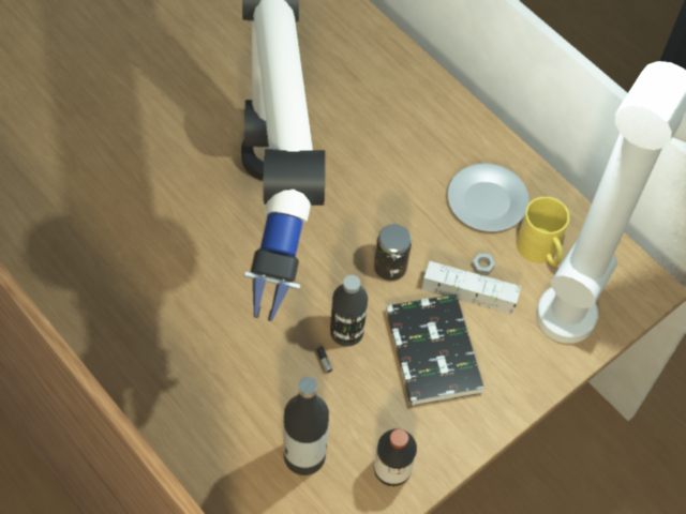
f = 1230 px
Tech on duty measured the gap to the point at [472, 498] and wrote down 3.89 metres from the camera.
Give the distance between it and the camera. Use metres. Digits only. 3.89
